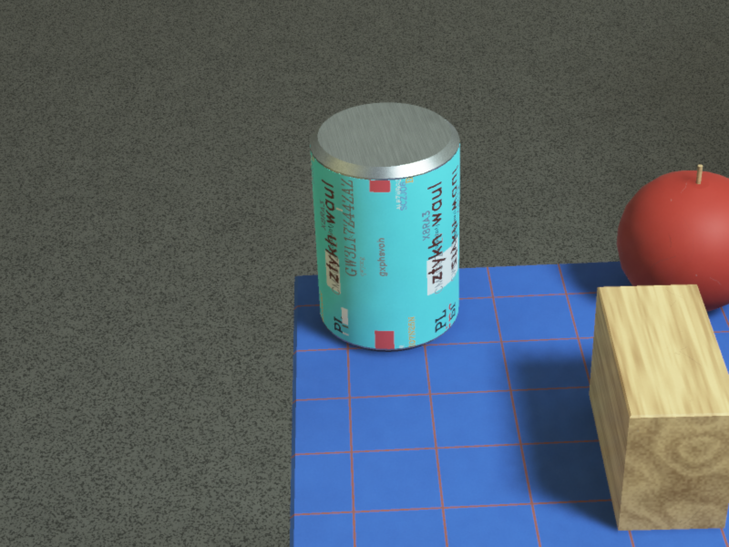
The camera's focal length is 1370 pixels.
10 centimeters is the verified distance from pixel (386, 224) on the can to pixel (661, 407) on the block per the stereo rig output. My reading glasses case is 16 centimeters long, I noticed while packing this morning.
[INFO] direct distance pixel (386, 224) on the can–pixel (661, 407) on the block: 10 centimeters.
